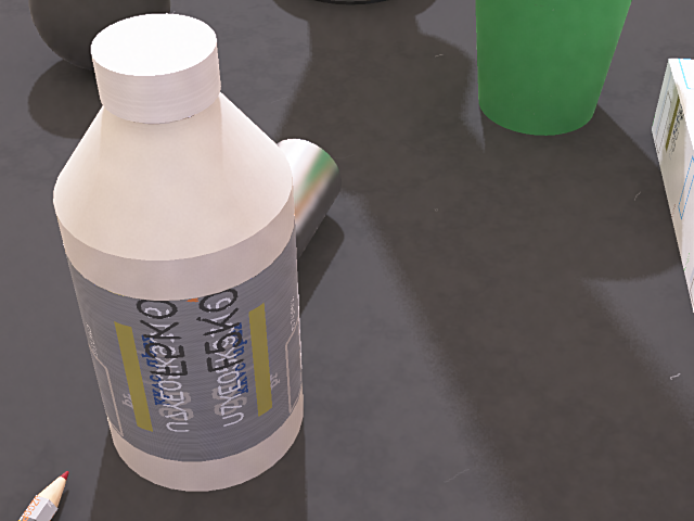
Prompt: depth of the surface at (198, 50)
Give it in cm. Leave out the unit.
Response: 23.6

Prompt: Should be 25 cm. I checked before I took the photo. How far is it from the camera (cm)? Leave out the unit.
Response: 25

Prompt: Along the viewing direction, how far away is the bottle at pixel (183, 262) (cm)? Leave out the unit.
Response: 25.8

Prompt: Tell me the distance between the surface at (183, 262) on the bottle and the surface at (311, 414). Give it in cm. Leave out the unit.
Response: 10.9

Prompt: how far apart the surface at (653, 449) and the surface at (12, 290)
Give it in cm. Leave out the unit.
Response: 25.1

